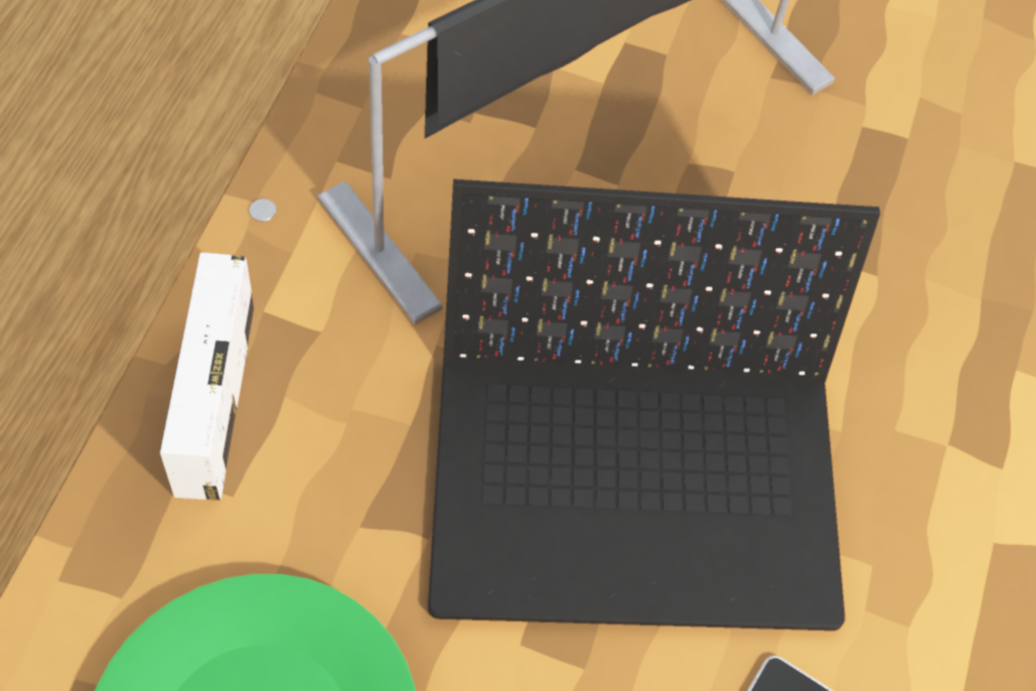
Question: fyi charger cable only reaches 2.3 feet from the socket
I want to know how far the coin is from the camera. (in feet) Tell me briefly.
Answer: 4.6 feet.

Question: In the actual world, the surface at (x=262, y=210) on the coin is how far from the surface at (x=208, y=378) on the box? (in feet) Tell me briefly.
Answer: About 0.8 feet, straight-line.

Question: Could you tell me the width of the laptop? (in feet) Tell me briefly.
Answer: Roughly 1.1 feet.

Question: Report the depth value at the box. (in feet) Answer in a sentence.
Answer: It's 3.9 feet away.

